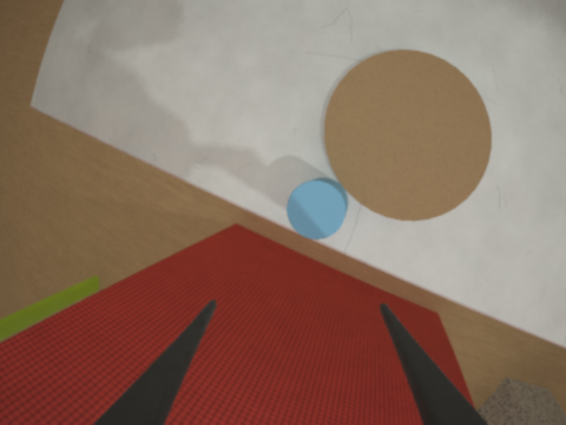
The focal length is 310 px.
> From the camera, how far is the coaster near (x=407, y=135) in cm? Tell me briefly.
Close to 16.3 cm.
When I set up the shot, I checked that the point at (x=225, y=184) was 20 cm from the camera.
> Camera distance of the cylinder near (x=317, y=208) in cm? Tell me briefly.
The camera is 15.6 cm from the cylinder near (x=317, y=208).
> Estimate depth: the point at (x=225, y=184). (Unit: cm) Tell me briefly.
The depth is 20 cm.
